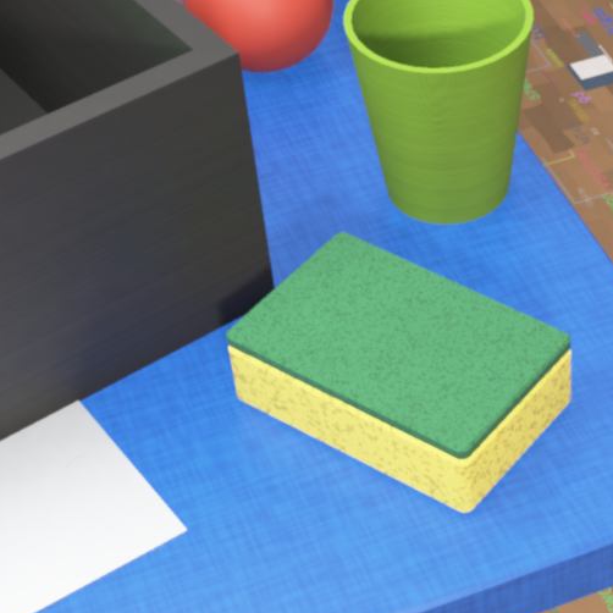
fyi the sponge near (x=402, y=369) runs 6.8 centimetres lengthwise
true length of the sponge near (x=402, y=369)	6.8 centimetres.
